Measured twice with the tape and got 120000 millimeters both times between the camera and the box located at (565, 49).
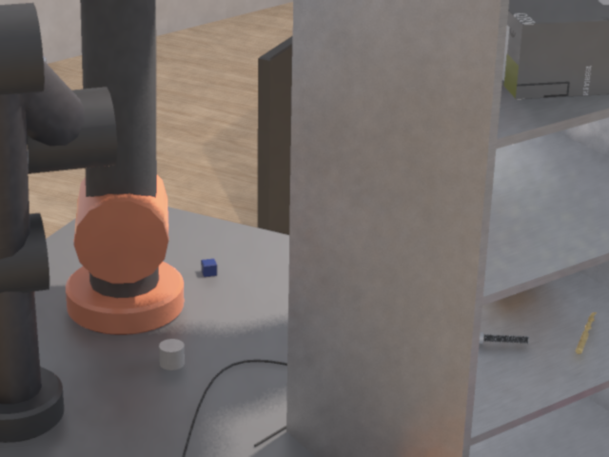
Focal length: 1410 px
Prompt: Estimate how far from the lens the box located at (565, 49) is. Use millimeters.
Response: It looks closer to 1156 millimeters, so I'd double-check that 120000 millimeters.

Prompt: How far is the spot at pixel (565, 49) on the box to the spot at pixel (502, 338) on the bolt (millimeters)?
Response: Looks like 324 millimeters.

